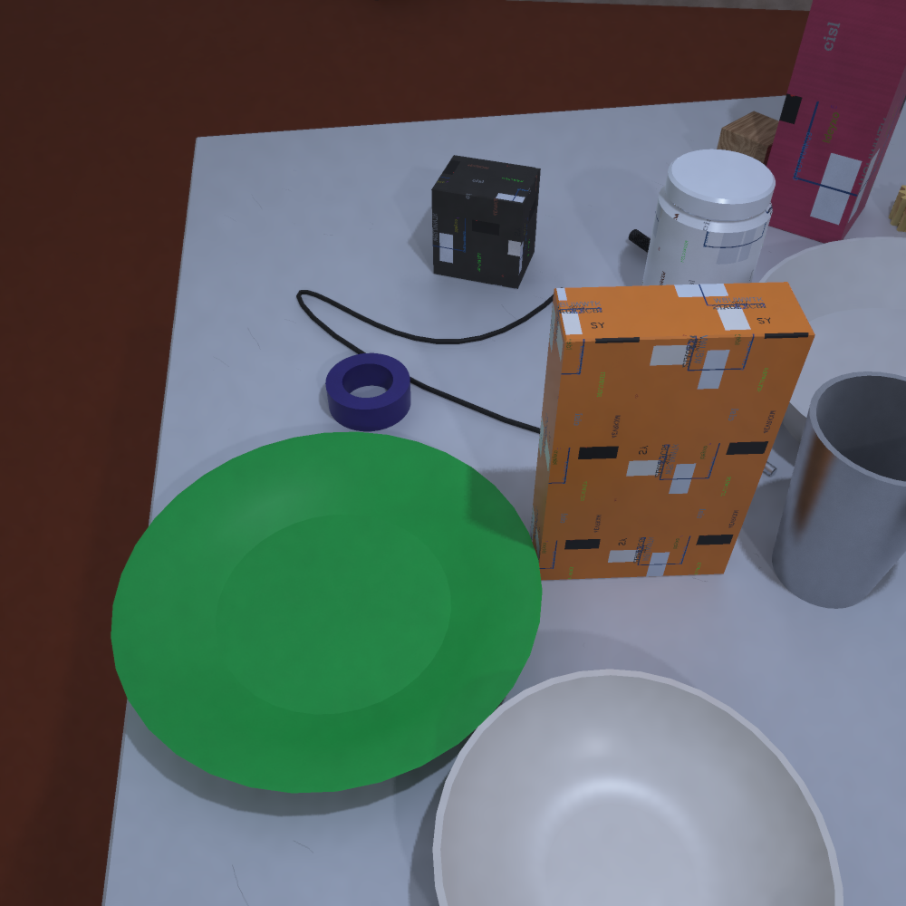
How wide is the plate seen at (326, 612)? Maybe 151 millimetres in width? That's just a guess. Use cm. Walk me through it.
Distance ≈ 42.1 cm
Opposite edges: (125, 691), (528, 532)
Span in pixels = √((528 - 125)² + (691 - 532)²) = 433 px
Focal length ≈ 860 px
Real span = distance · span in pixels / focal length = 42.1 · 433 / 860 = 21.2 cm
